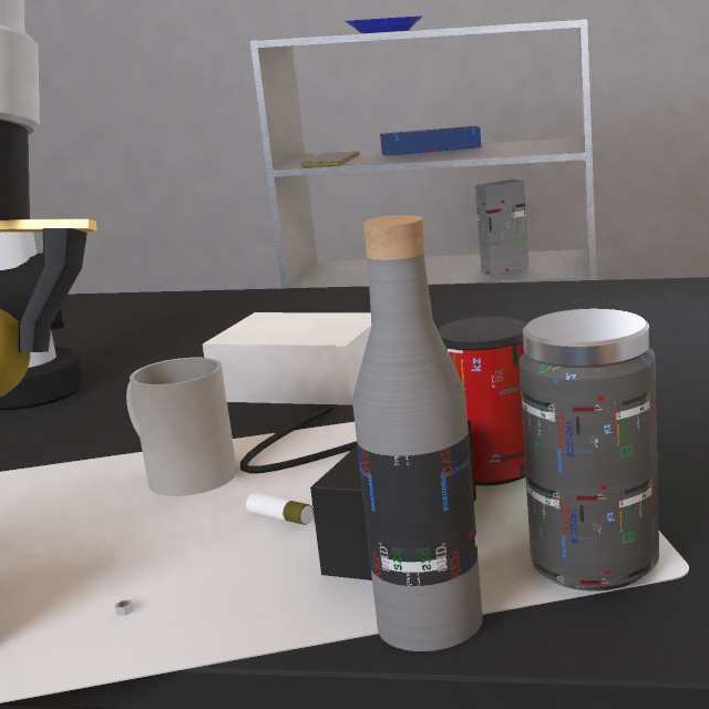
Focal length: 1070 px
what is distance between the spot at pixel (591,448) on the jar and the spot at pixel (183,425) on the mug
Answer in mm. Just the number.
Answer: 340
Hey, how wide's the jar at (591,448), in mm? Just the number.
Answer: 76
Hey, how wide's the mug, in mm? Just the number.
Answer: 66
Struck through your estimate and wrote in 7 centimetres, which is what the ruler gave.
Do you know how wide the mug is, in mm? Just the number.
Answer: 70
